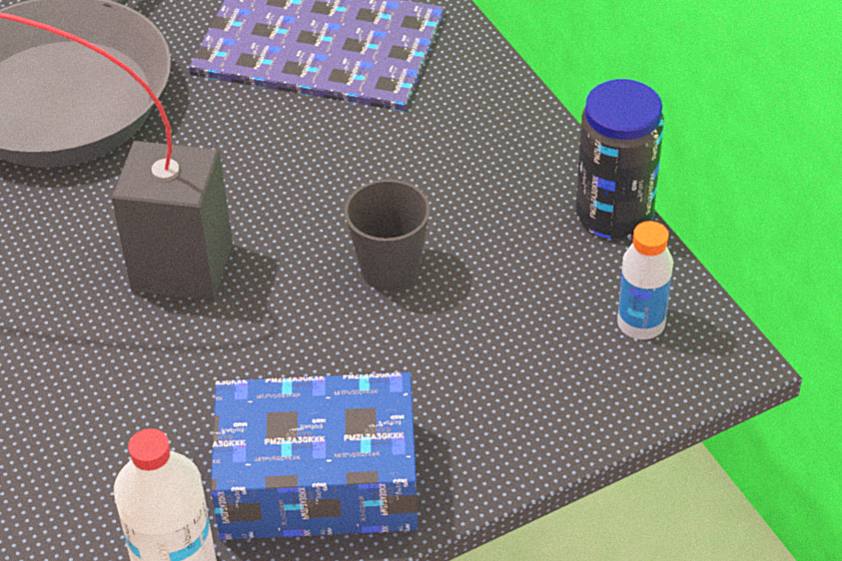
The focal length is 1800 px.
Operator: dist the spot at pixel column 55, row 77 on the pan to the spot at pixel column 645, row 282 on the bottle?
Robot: 70 centimetres
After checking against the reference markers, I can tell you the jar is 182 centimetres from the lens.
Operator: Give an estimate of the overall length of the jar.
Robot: 17 centimetres
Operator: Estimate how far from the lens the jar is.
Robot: 182 centimetres
